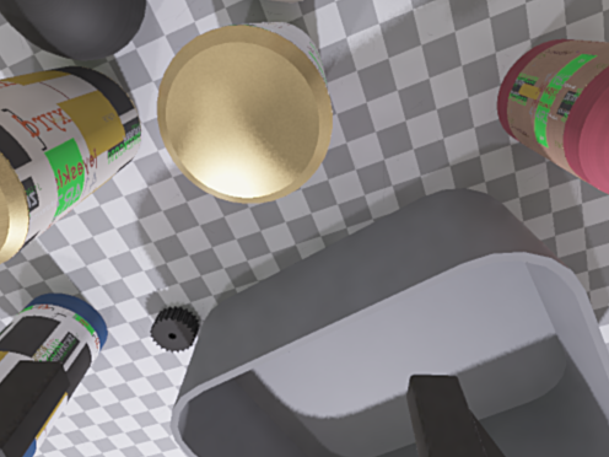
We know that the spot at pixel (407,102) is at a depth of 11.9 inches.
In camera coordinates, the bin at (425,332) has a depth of 15.7 inches.
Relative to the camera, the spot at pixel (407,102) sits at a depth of 11.9 inches.
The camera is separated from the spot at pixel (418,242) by 11.4 inches.
